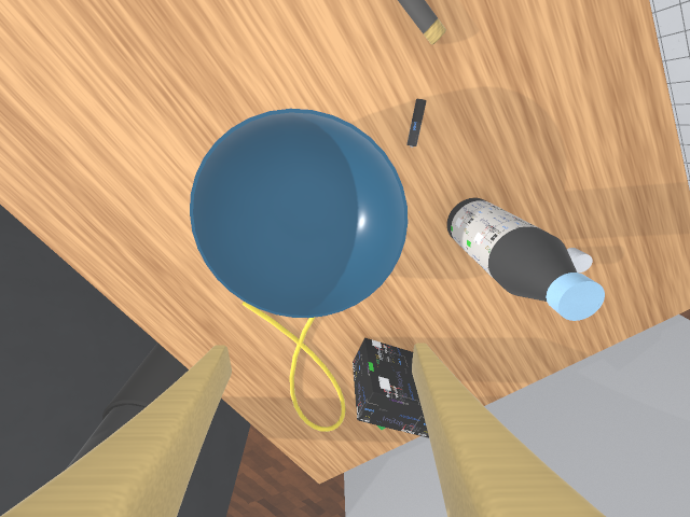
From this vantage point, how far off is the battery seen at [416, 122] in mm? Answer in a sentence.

I'd estimate 321 millimetres.

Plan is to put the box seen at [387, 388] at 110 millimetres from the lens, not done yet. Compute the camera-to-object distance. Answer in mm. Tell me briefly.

Somewhere near 362 millimetres.

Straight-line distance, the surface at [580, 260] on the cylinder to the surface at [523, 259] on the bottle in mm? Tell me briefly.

Around 198 millimetres.

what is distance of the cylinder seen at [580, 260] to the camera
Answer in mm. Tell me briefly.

Around 378 millimetres.

